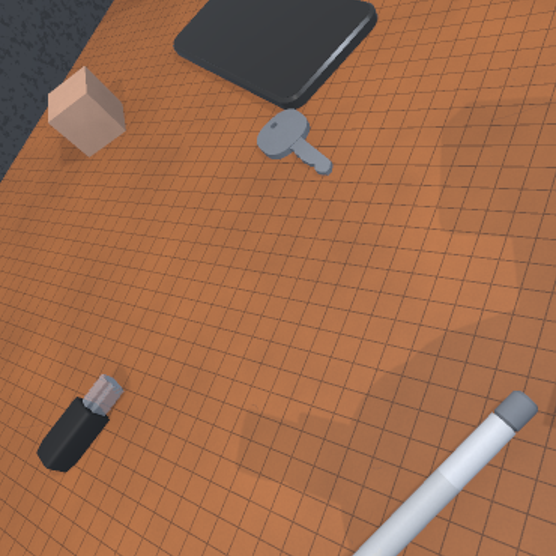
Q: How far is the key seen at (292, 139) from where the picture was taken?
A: Roughly 26.4cm.
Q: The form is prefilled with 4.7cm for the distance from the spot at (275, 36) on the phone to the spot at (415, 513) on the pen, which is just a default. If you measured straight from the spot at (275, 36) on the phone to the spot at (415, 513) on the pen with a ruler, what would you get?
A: About 26.7cm, straight-line.
